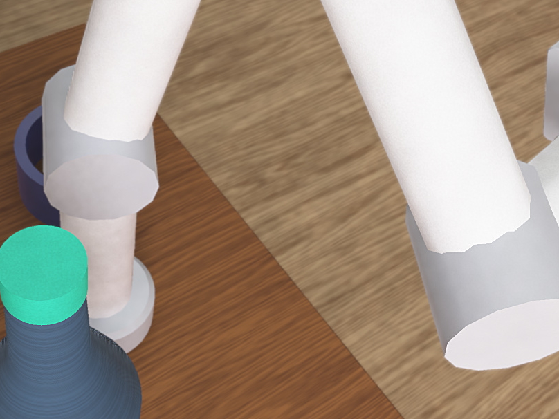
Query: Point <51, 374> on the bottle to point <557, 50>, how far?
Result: Somewhere around 26.7 cm.
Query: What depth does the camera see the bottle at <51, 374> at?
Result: Approximately 33.8 cm.
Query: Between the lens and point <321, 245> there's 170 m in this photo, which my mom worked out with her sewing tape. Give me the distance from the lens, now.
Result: Roughly 169 cm. The 170 m figure must have the wrong number or unit.
